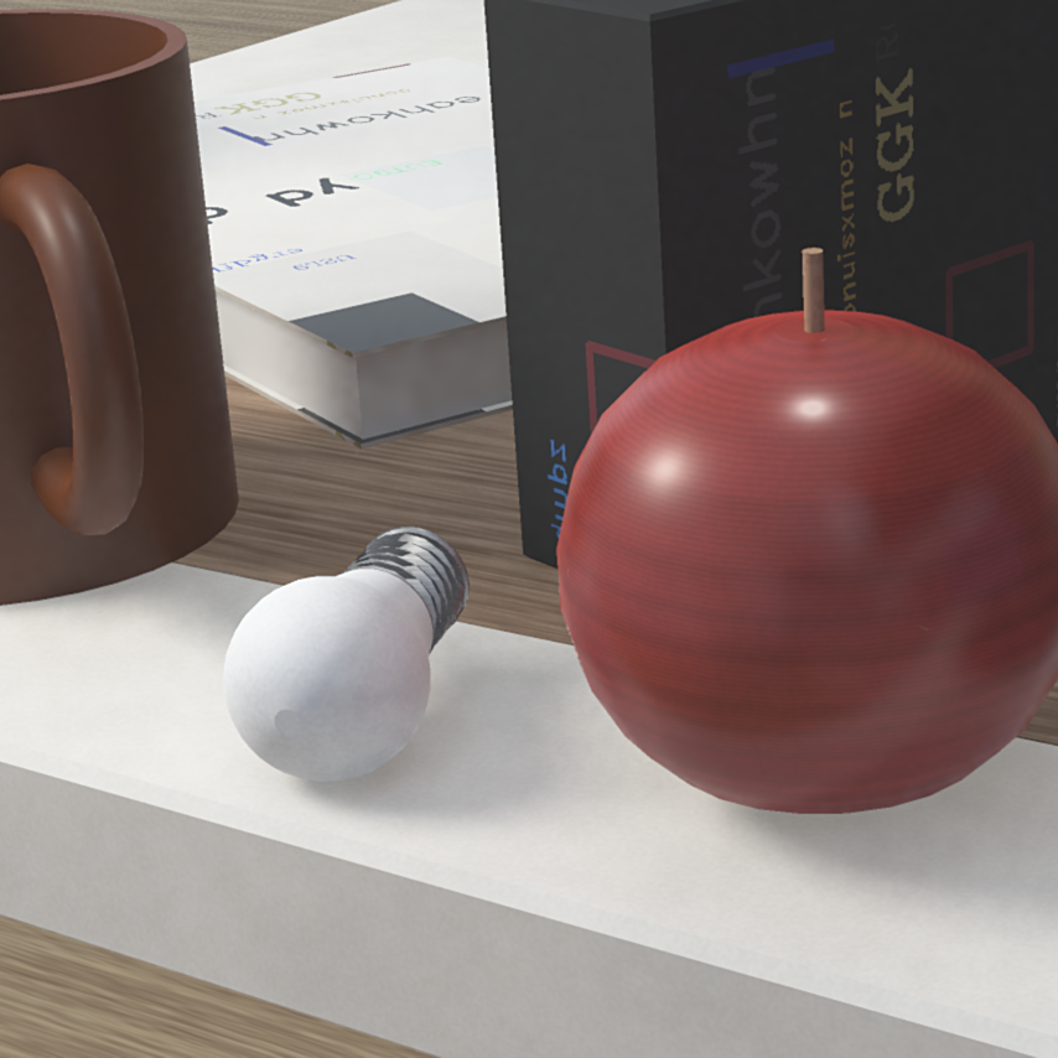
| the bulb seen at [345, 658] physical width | 2.5 centimeters |
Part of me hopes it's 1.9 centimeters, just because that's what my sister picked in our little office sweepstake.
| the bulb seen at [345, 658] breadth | 2.5 centimeters |
